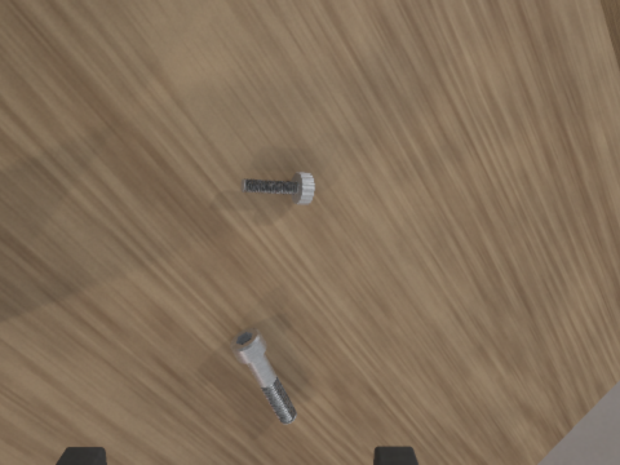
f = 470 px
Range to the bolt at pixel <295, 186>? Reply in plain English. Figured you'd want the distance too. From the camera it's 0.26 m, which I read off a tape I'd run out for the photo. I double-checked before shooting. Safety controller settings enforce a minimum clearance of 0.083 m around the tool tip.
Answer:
The distance from the camera to the bolt at pixel <295, 186> is 0.26 m.
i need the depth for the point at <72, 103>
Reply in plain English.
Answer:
Relative to the camera, the point at <72, 103> sits at a depth of 0.217 m.
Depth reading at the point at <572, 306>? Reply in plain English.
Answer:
Seen from the camera, the point at <572, 306> lies at a depth of 0.405 m.
